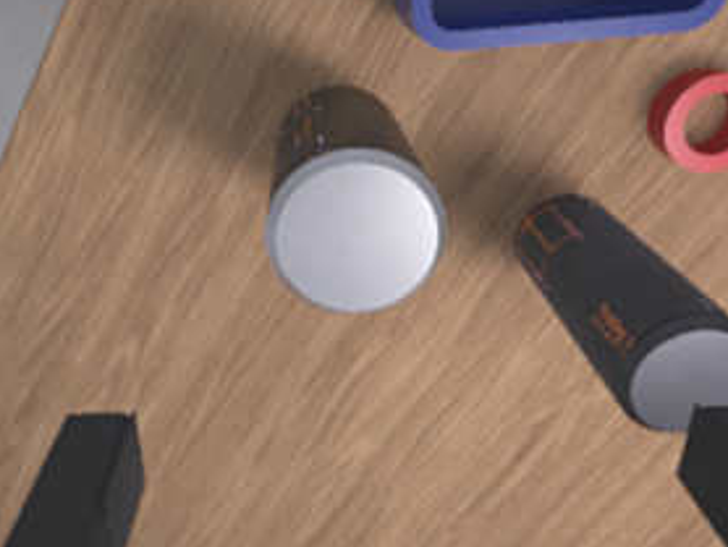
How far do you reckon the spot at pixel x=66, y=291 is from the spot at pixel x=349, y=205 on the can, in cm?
22.1

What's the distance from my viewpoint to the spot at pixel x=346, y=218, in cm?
23.3

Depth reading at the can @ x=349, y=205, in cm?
23.1

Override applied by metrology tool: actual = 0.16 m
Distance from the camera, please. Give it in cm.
16

